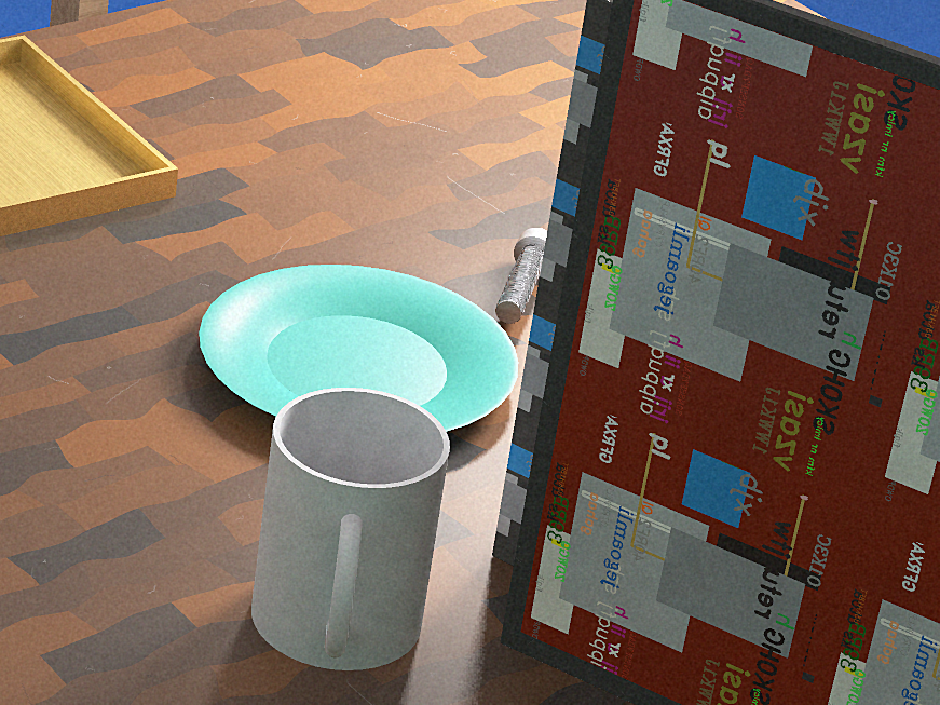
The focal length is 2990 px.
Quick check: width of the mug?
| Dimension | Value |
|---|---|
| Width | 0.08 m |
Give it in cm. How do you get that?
Real size = 8.0 cm, as given
Answer: 8.0 cm
